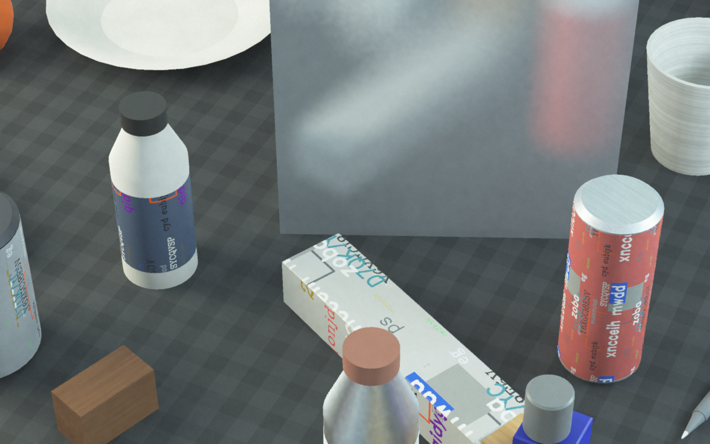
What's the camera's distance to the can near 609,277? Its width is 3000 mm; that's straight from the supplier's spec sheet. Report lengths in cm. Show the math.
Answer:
3000 mm can't be right, so I'll go by the picture.
Actual size: about 5.2 cm
Edges: (566, 272), (651, 285)
Size in the image = sqrt((651 - 566)^2 + (285 - 272)^2) = 86 px
Focal length: about 1670 px
Depth = focal length * actual size / size in the image = 1670 * 5.2 / 86 = 101.0 cm
